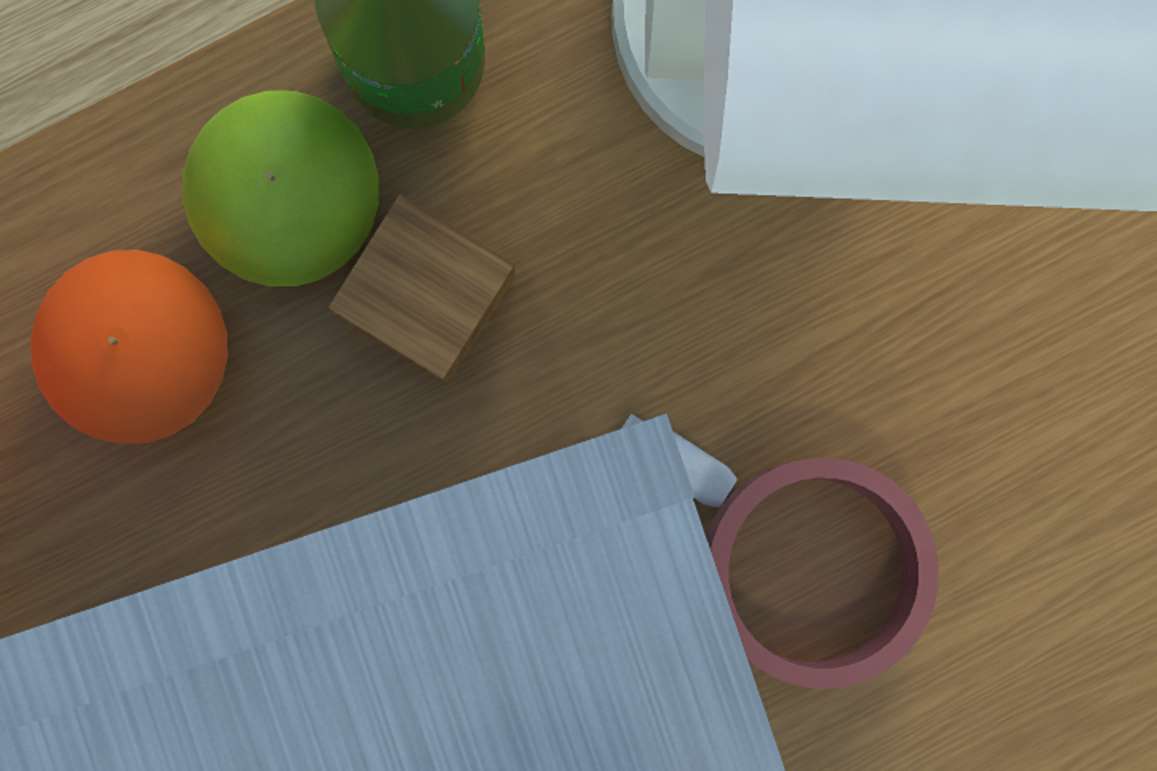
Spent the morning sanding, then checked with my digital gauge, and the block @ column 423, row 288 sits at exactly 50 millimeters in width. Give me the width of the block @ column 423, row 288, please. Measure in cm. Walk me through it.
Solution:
Real size: about 5.0 cm (as stated)
There's nothing to calculate: the width is 5.0 cm.
